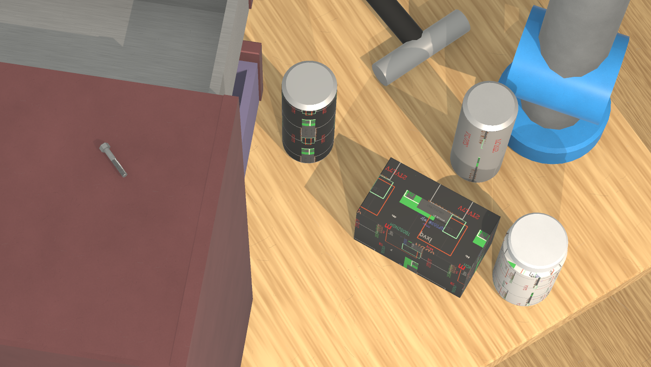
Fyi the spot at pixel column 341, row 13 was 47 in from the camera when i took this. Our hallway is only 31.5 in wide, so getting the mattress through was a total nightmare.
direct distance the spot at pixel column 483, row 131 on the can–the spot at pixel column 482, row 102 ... 0.8 in
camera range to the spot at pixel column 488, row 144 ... 42.4 in
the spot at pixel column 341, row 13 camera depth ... 47 in
